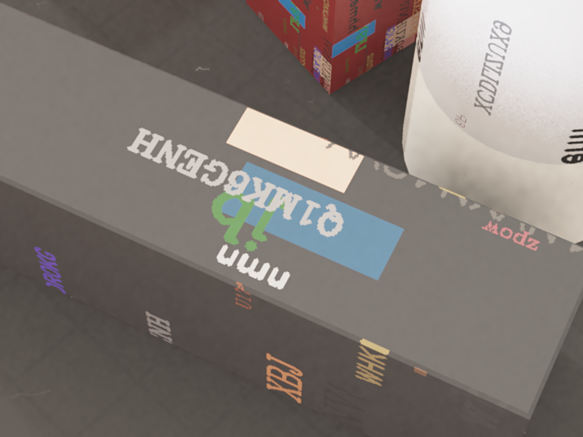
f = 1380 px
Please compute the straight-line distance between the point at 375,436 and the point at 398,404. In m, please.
0.024
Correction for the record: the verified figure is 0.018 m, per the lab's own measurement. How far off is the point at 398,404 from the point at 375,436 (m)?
0.018
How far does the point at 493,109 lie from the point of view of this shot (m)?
0.216
